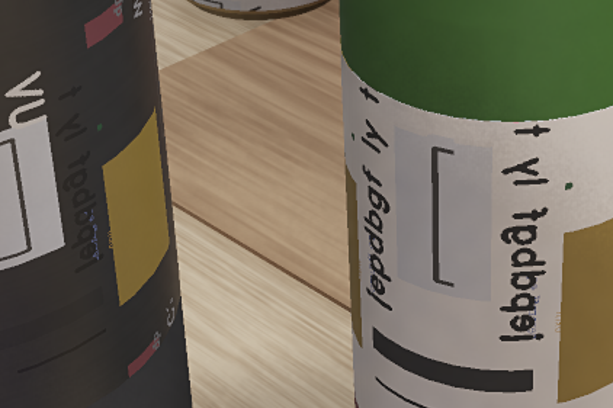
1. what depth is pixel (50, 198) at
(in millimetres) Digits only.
251
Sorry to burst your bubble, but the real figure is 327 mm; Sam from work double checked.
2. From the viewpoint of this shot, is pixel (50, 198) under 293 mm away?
No.
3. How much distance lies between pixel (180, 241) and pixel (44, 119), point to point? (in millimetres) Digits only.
182
